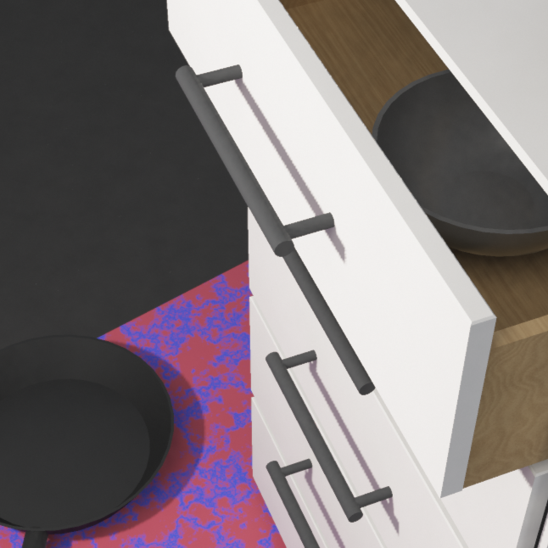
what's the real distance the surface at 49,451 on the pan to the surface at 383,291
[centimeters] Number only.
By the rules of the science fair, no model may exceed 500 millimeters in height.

77.5

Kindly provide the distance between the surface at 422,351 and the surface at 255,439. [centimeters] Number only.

66.1

